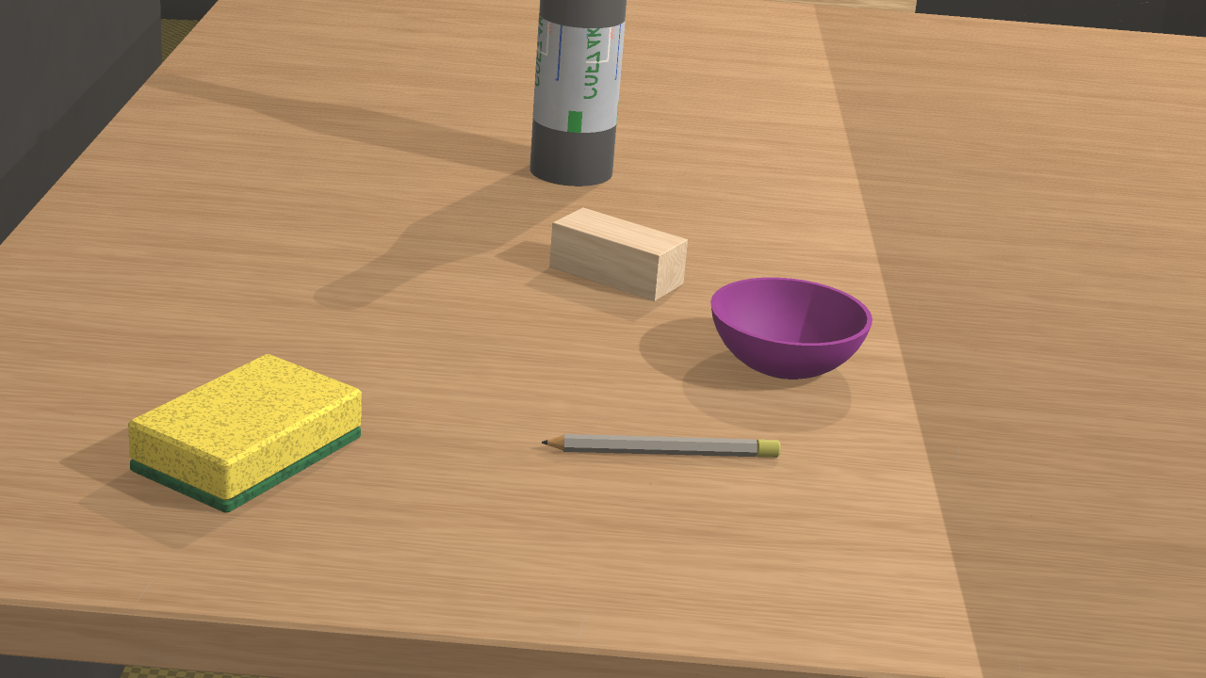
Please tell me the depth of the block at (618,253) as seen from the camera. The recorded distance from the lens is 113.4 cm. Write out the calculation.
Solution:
Depth ≈ 113.4 cm (your figure)
No estimate is needed, so the answer is 113.4 cm.
